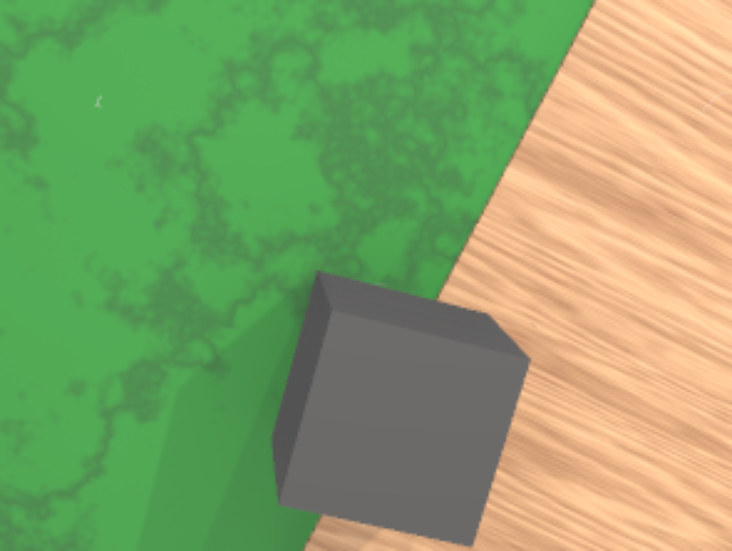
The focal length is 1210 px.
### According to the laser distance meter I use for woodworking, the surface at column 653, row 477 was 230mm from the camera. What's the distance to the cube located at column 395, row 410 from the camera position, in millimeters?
188mm

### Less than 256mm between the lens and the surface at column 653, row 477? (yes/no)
yes

